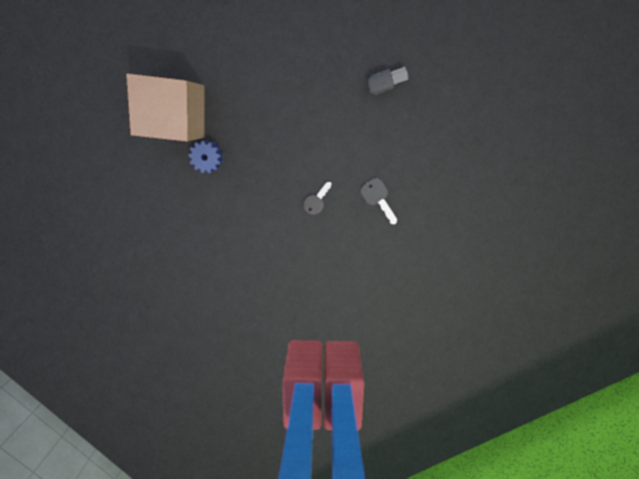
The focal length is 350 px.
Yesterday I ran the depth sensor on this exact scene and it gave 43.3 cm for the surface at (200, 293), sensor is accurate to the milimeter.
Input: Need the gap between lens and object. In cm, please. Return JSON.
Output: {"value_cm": 43.3}
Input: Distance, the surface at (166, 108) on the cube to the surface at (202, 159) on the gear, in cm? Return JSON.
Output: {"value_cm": 6.3}
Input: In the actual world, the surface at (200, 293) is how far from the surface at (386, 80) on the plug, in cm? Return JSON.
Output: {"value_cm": 32.1}
